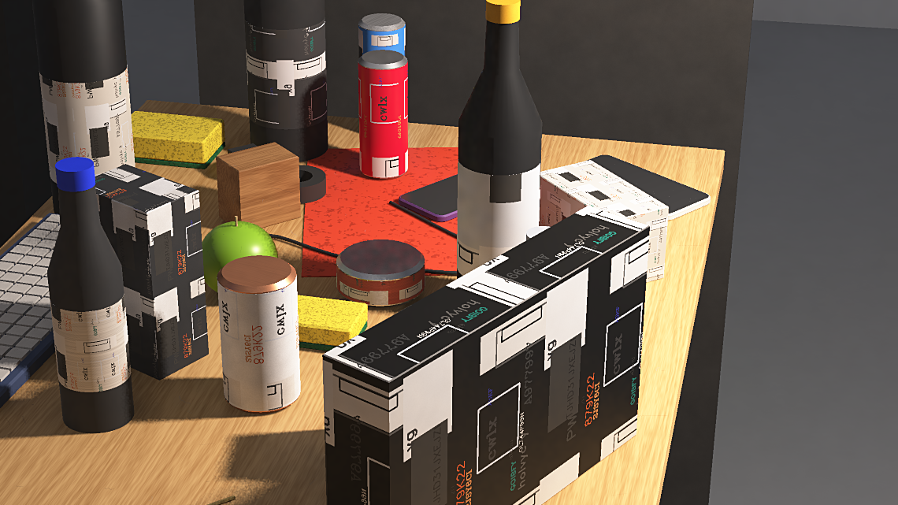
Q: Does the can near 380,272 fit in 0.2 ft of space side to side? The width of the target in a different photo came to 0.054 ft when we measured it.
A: no
